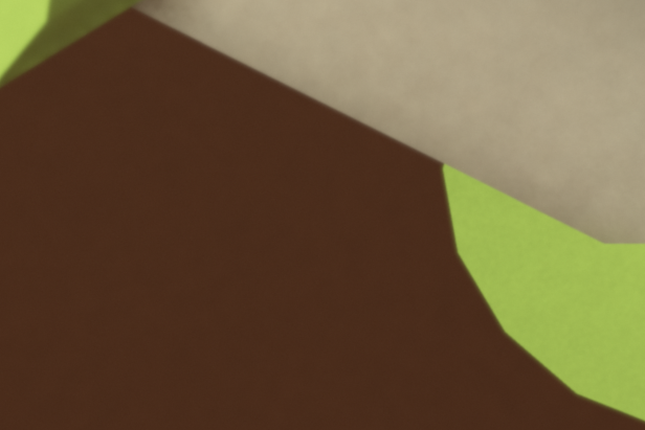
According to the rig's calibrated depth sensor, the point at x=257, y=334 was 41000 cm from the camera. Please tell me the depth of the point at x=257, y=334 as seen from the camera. It looks closer to 197.4 cm, so I'd double-check that 41000 cm.
